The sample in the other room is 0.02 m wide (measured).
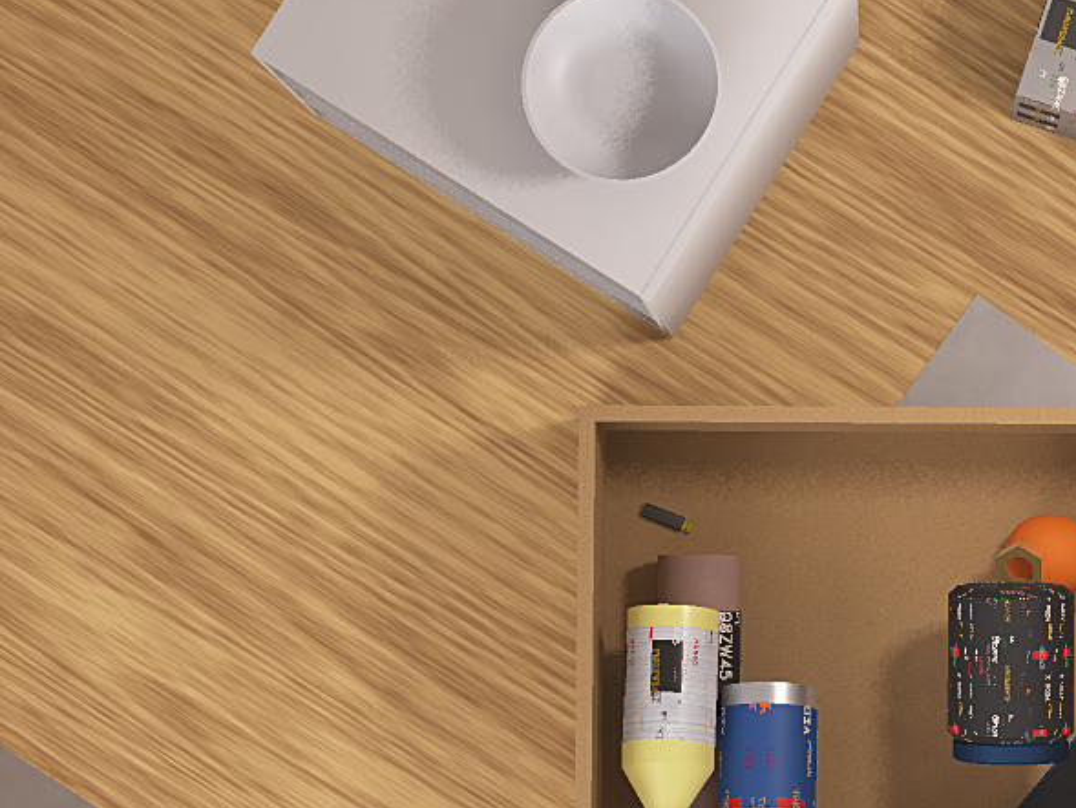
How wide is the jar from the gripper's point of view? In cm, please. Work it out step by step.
Depth ~ 444.6 cm
Opposite edges: (949, 673), (1073, 673)
Apparent size = 1073 - 949 = 124 px
Focal length ~ 6350 px
Actual size = depth * apparent size / focal length = 444.6 * 124 / 6350 = 8.7 cm
